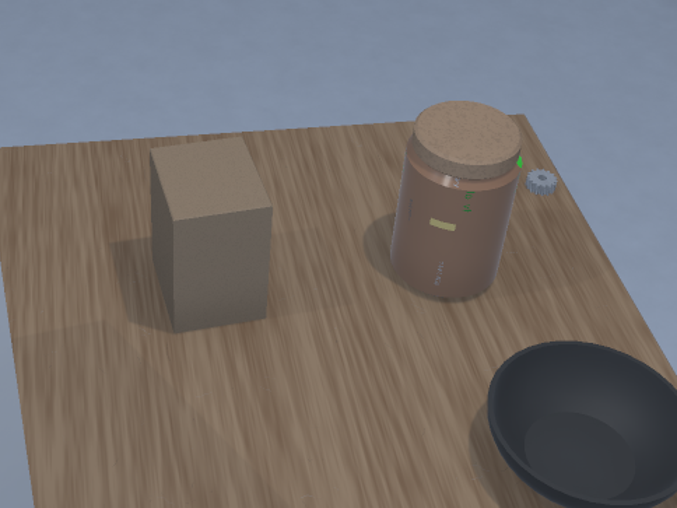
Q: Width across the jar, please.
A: Approximately 0.071 m.
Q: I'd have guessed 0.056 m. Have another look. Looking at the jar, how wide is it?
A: Approximately 0.071 m.
